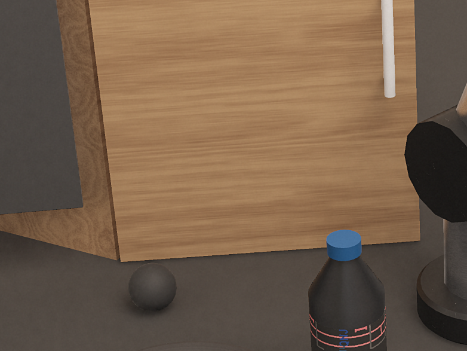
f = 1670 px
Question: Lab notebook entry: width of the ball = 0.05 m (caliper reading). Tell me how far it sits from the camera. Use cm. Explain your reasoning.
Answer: Actual size = 5.0 cm (from the question)
Opposite edges: (128, 287), (176, 287)
Size in pixels = 176 - 128 = 48 px
Depth = focal length × actual size / size in pixels = 1670 × 5.0 / 48 = 174.0 cm
